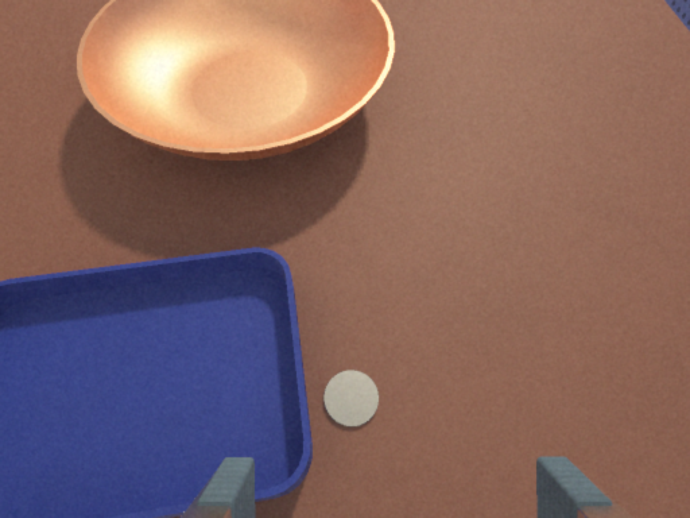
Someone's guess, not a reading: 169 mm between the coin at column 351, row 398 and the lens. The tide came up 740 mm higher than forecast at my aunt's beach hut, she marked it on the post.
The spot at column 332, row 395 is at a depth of 208 mm.
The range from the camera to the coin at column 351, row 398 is 208 mm.
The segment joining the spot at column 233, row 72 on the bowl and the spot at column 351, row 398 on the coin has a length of 240 mm.
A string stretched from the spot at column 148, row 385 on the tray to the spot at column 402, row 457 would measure 121 mm.
